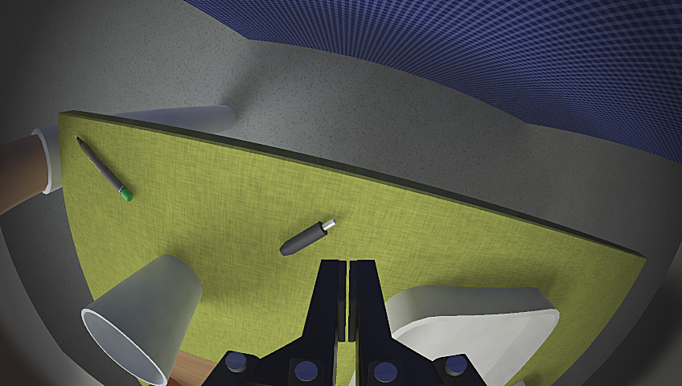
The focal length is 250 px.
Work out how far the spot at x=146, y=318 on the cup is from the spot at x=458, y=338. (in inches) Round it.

Approx. 12 inches.

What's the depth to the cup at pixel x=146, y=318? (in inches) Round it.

Approx. 5 inches.

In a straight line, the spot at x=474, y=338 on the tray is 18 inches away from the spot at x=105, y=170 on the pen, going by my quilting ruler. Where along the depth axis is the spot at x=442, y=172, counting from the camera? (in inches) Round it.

Approx. 33 inches.

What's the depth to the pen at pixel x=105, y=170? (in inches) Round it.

Approx. 7 inches.

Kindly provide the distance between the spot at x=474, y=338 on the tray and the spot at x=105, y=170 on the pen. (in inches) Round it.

18 inches.

